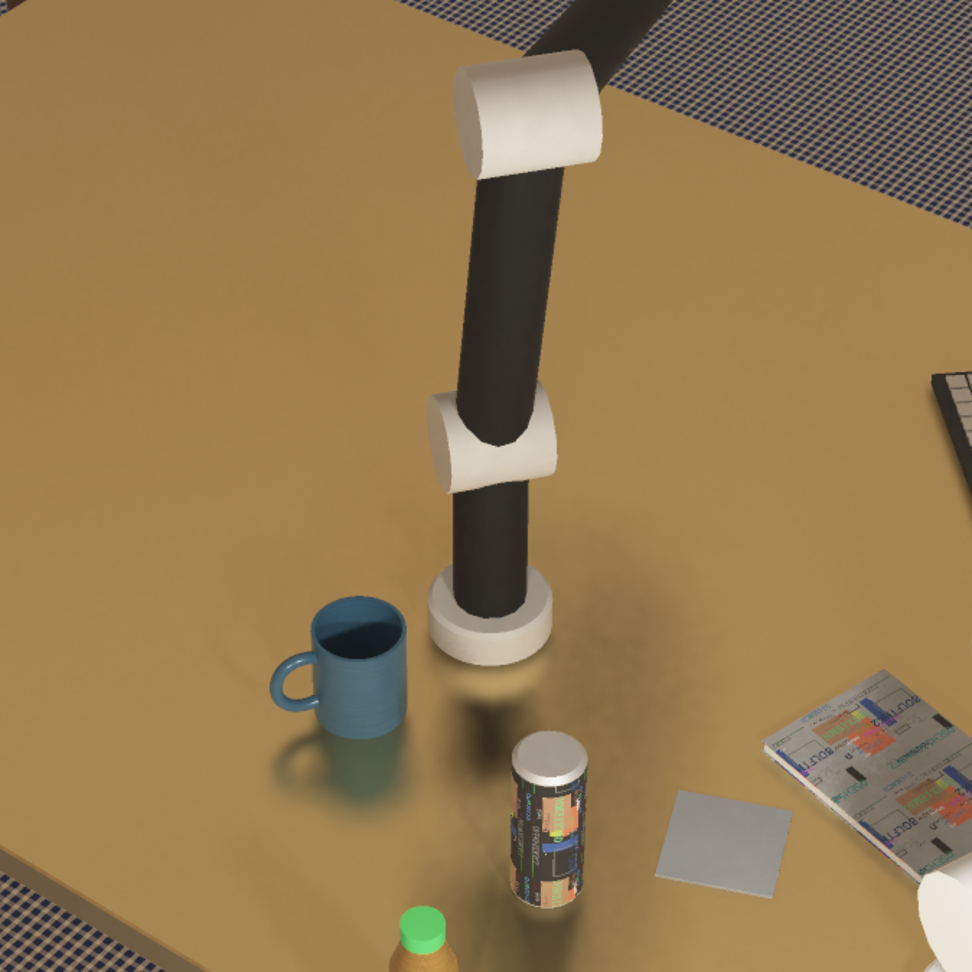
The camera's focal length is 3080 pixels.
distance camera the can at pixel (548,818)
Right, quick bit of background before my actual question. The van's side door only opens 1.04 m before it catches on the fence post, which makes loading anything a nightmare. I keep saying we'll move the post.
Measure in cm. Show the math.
Physical span ≈ 5.2 cm
Opposite edges: (511, 818), (584, 821)
Span in the image = √((584 - 511)² + (821 - 818)²) = 73 px
Distance from the camera = focal length × physical span / span in the image = 3080 × 5.2 / 73 = 219.4 cm
